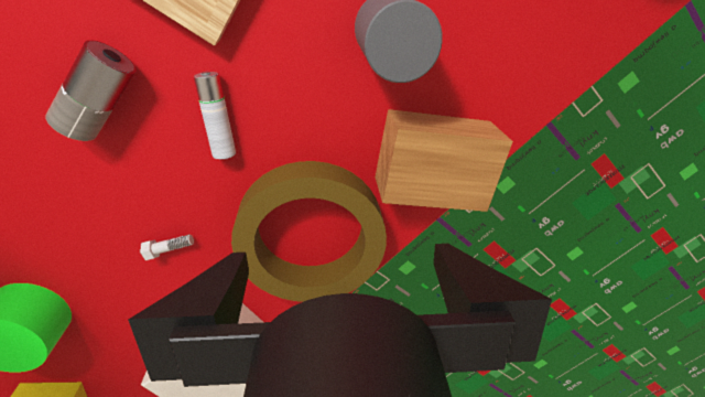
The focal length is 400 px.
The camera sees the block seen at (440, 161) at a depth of 0.24 metres.
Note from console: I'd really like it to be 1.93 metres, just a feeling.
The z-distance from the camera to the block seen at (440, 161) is 0.24 metres.
